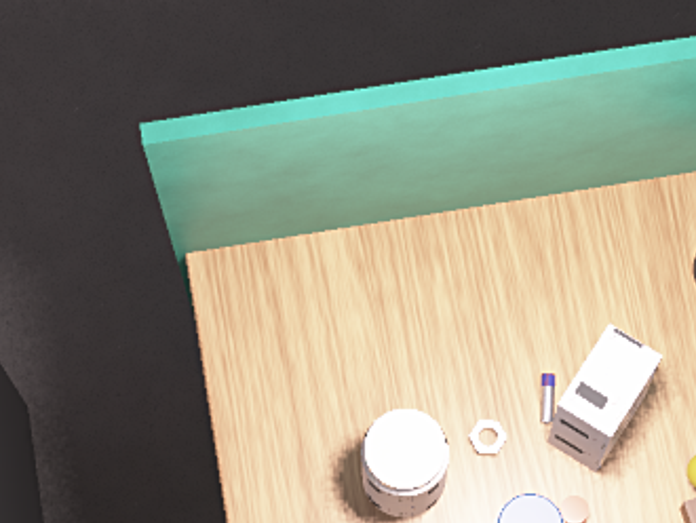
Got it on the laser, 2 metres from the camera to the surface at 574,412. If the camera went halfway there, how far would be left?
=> 1 metre.
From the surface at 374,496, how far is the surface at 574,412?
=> 0.2 metres.
